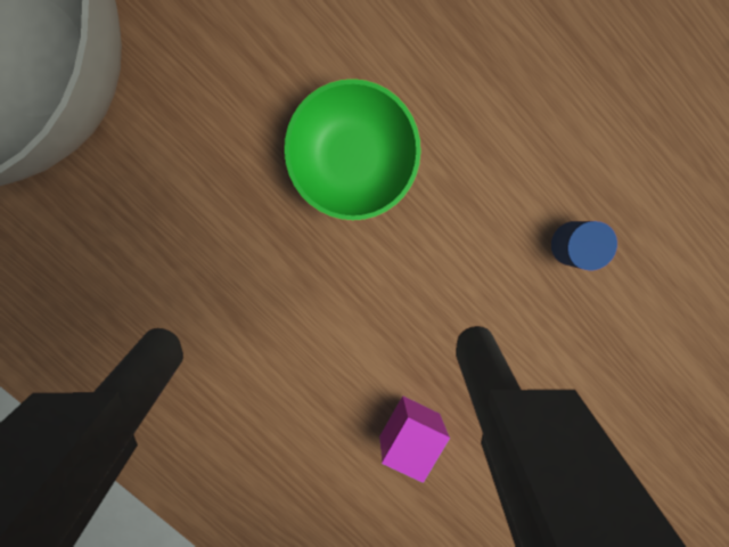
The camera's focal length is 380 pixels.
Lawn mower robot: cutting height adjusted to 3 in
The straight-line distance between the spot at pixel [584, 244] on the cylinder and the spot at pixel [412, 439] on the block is 7 in.
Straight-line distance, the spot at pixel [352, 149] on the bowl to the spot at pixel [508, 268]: 6 in.
